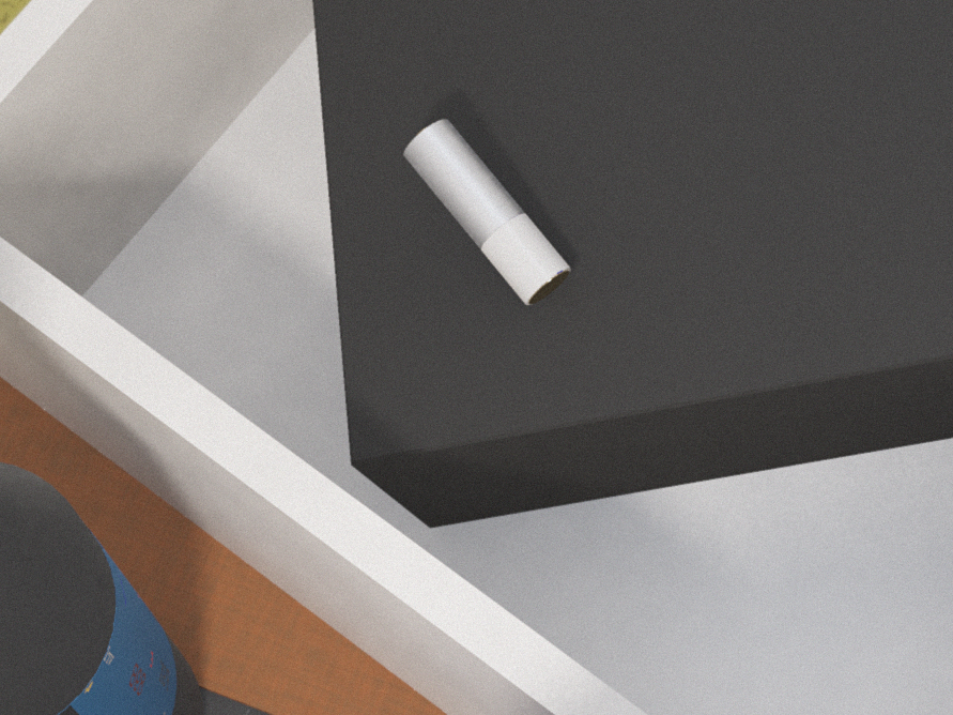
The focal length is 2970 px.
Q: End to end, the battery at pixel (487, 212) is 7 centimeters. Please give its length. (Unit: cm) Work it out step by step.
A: Actual size = 7.0 cm (from the question)
There's nothing to calculate: the length is 7.0 cm.
